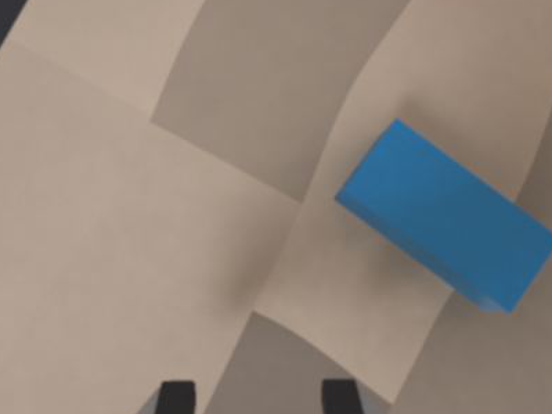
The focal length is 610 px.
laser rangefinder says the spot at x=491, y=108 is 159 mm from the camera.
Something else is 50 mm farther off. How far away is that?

209 mm.

